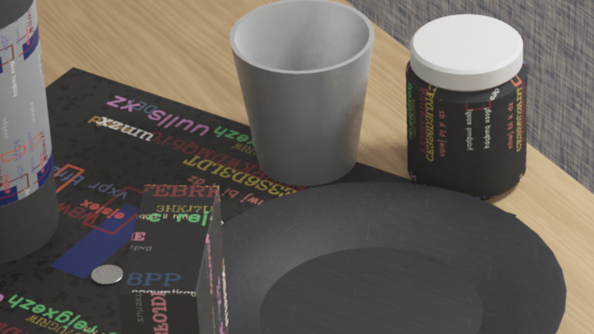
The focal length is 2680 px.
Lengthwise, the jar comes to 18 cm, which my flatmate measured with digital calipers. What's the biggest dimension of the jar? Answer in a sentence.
It's 18 cm long.

